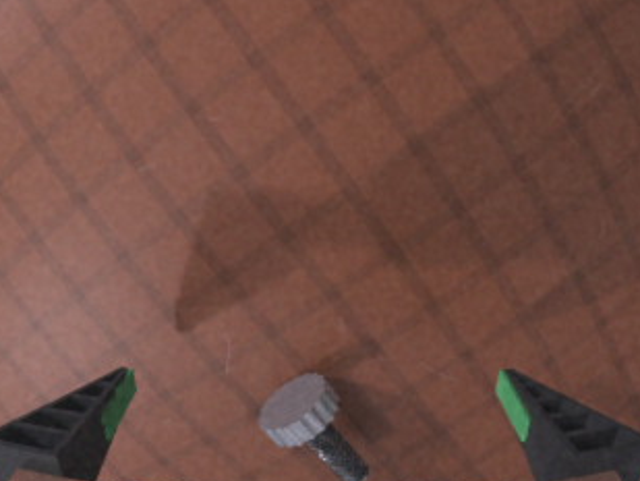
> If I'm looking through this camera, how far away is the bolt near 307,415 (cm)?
The scene depth at the bolt near 307,415 is 13.4 cm.
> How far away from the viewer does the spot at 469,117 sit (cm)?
The spot at 469,117 is at a depth of 13.2 cm.
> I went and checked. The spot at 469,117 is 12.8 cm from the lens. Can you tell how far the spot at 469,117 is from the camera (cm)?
The range from the camera to the spot at 469,117 is 12.8 cm.
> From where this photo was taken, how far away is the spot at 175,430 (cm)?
Measured from the camera, the spot at 175,430 is 15.7 cm away.
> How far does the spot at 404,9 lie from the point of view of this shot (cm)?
The z-distance from the camera to the spot at 404,9 is 11.9 cm.
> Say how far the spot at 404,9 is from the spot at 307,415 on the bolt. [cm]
A string stretched from the spot at 307,415 on the bolt to the spot at 404,9 would measure 10.8 cm.
